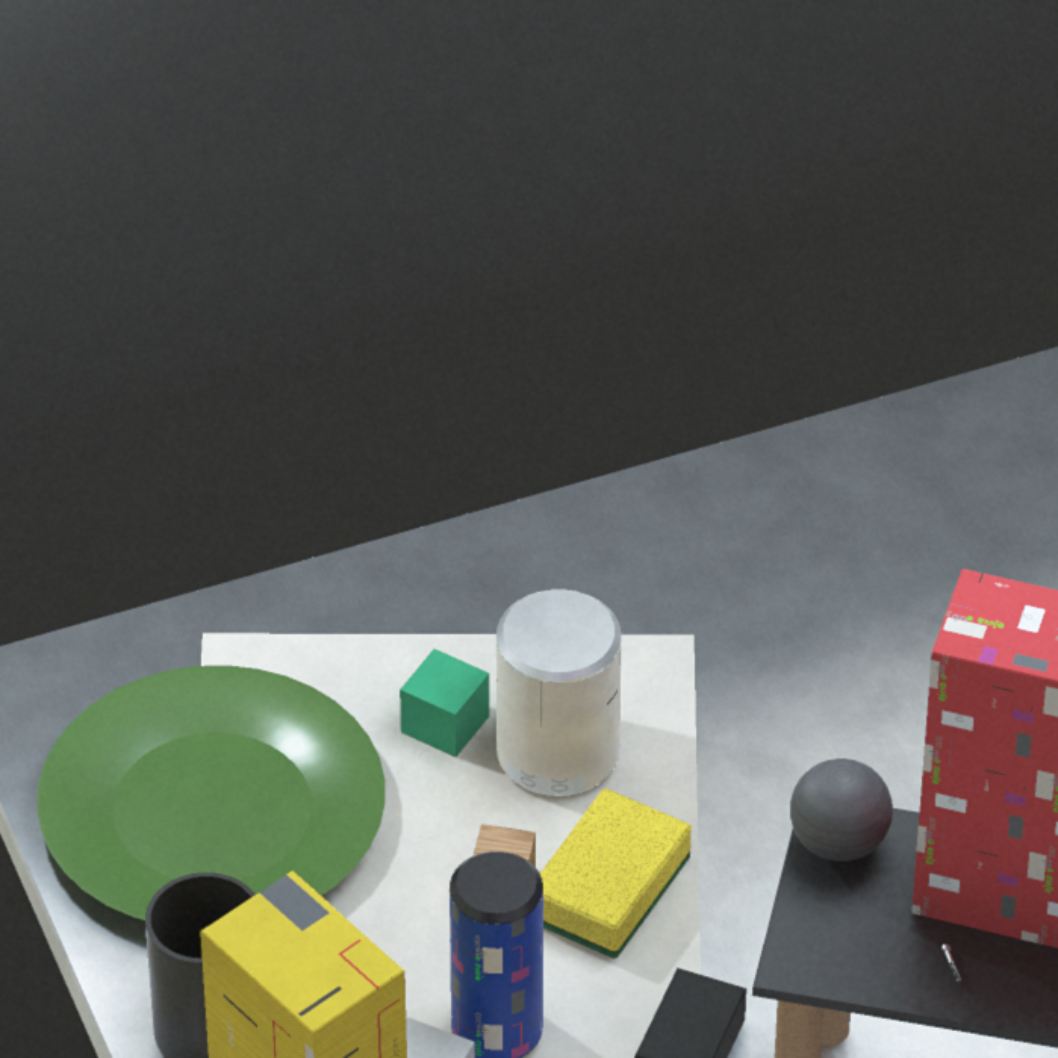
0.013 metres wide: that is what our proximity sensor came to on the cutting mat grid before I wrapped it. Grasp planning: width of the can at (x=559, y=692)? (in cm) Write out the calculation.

Distance from the camera ~ 346.2 cm
Endpoints: (497, 692), (619, 692)
Size in the image = 619 - 497 = 122 px
Focal length ~ 5860 px
Real size = distance from the camera * size in the image / focal length = 346.2 * 122 / 5860 = 7.2 cm
